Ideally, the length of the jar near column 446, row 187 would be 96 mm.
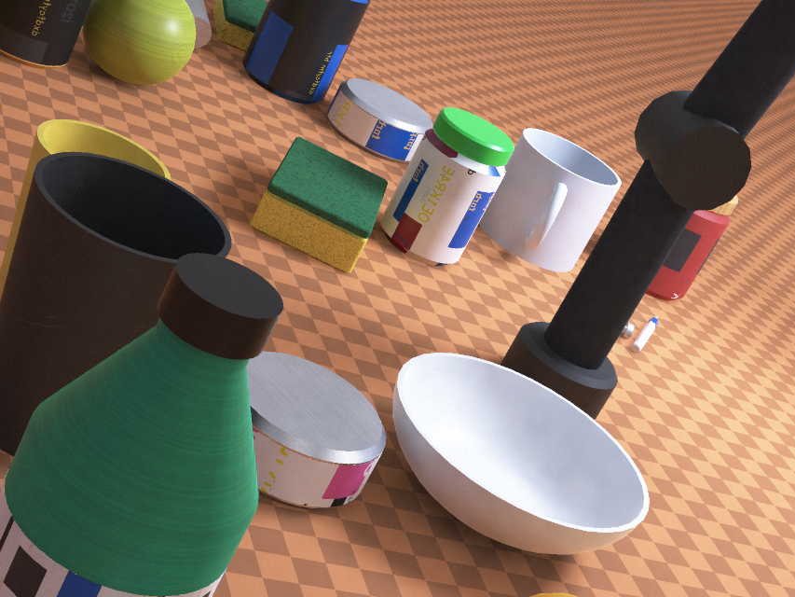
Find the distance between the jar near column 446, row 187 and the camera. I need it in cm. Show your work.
Physical size ~ 10.7 cm
Edge pixels: (410, 256), (482, 120)
Size in pixels = sqrt((482 - 410)**2 + (256 - 120)**2) = 154 px
Focal length ~ 1430 px
Depth = focal length * physical size / size in pixels = 1430 * 10.7 / 154 = 99.4 cm
